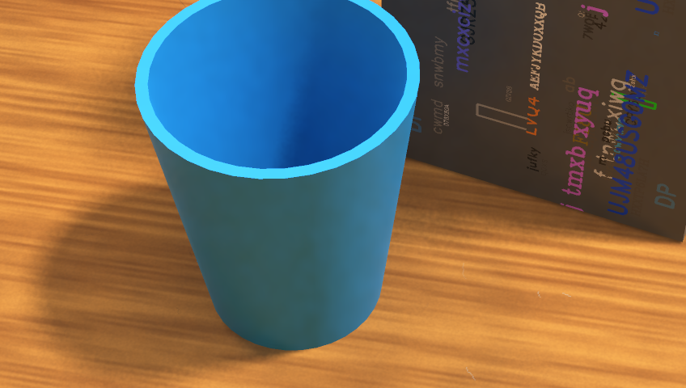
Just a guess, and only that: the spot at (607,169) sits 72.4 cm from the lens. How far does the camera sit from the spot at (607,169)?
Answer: 41.7 cm
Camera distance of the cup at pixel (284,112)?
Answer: 40.9 cm
